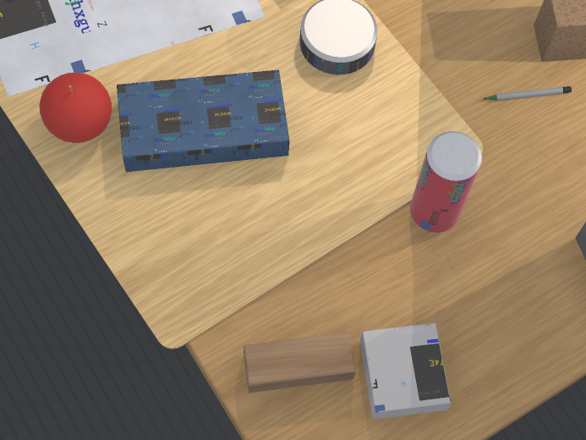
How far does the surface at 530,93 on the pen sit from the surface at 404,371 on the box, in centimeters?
around 36.3 cm

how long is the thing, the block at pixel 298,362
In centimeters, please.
around 10.5 cm

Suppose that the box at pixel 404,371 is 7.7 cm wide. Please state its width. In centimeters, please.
7.7 cm

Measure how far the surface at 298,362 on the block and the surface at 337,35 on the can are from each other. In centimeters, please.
around 37.3 cm

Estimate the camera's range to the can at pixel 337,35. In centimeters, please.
around 127.2 cm

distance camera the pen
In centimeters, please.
around 129.6 cm

